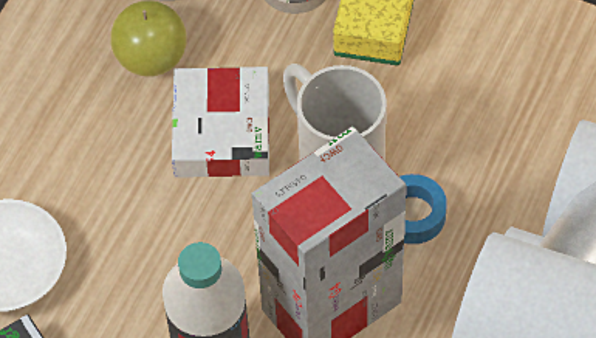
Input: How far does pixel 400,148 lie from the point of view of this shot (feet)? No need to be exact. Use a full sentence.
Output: Seen from the camera, pixel 400,148 lies at a depth of 6 ft.
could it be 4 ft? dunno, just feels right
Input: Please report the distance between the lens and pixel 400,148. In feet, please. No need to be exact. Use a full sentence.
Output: The scene depth at pixel 400,148 is 6 ft.
